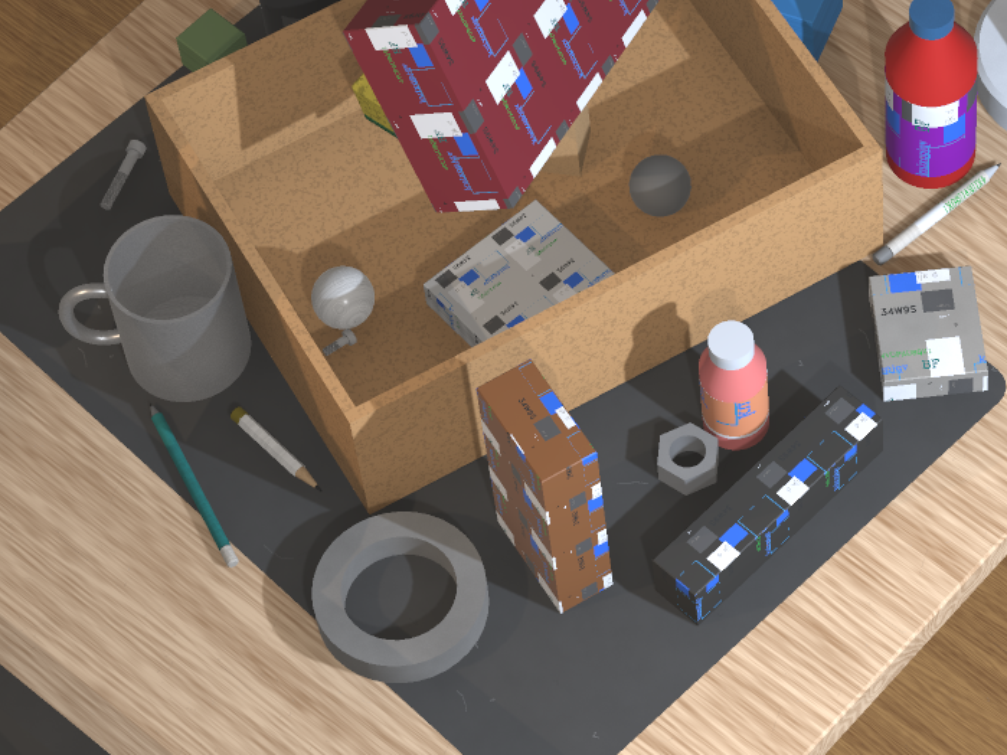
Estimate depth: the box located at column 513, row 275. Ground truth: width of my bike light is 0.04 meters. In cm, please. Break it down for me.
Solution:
Physical span: about 10.7 cm
Edges: (453, 328), (575, 236)
Span in the image = sqrt((575 - 453)^2 + (328 - 236)^2) = 153 px
Focal length: about 4280 px
Distance from the camera = focal length * physical span / span in the image = 4280 * 10.7 / 153 = 299.3 cm
